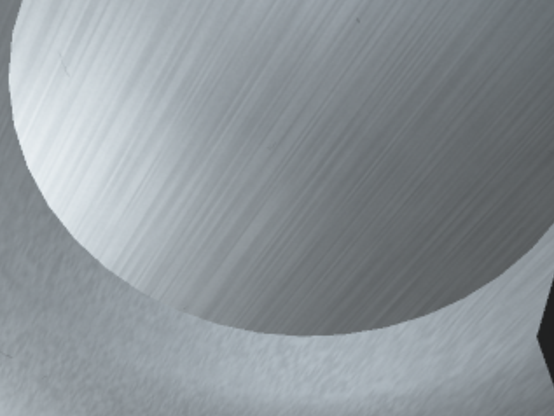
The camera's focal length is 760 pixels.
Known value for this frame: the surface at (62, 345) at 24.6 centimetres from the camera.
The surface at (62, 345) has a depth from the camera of 24.6 centimetres.
